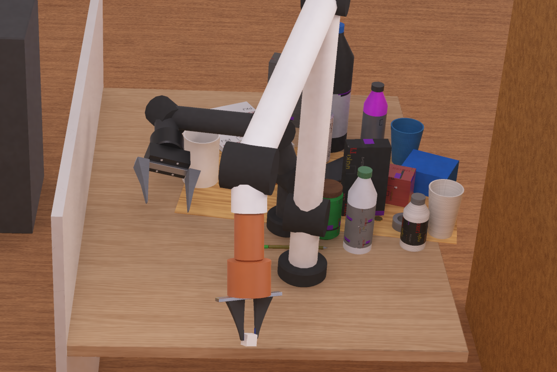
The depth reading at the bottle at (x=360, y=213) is 9 feet.
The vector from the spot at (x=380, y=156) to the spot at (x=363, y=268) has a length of 0.8 feet.
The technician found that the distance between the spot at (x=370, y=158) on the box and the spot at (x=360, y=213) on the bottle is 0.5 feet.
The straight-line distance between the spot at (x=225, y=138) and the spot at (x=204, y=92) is 0.9 feet.
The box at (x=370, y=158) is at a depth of 9 feet.
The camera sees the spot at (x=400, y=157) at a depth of 9.8 feet.
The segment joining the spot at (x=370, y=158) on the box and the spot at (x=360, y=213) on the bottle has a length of 0.5 feet.
